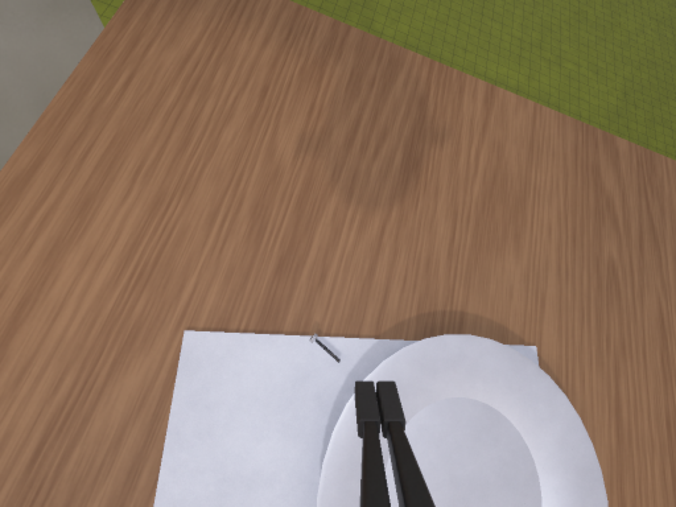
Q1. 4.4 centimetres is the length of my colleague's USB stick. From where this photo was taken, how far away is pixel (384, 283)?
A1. 25.9 centimetres

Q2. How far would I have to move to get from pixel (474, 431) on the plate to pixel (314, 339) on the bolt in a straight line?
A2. 13.9 centimetres

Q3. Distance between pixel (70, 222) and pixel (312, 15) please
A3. 29.9 centimetres

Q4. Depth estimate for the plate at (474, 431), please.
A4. 23.4 centimetres

